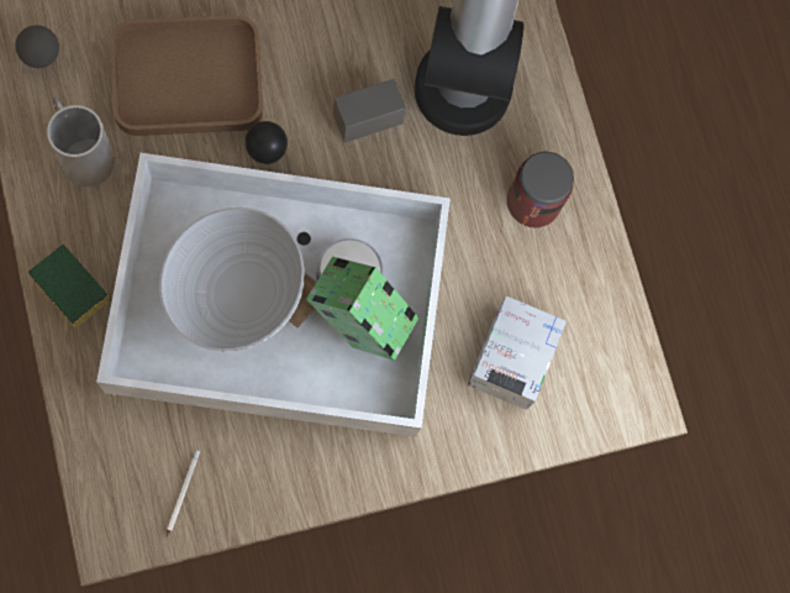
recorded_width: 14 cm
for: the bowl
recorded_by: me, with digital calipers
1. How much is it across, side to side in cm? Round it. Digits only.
14
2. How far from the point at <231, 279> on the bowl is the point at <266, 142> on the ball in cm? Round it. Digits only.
15
